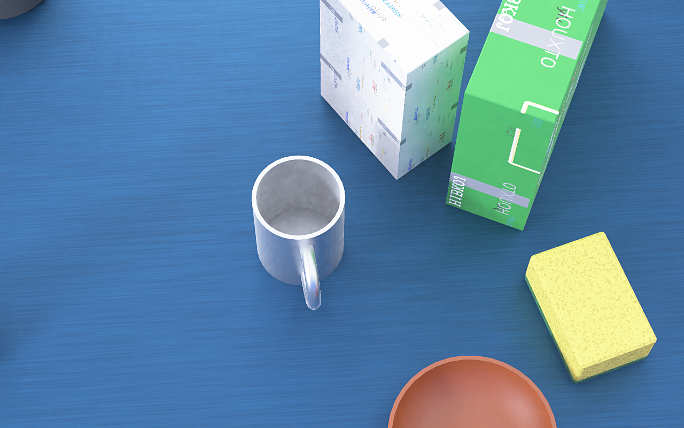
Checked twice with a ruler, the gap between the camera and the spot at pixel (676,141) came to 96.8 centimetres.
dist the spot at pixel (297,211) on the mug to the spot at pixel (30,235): 17.5 centimetres
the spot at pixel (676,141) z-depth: 96.8 centimetres
